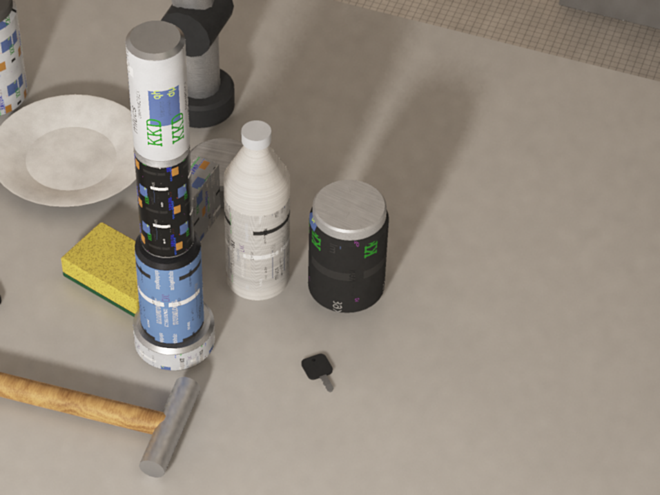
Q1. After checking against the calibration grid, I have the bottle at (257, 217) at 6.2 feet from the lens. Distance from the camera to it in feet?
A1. In camera coordinates, the bottle at (257, 217) has a depth of 6.2 feet.

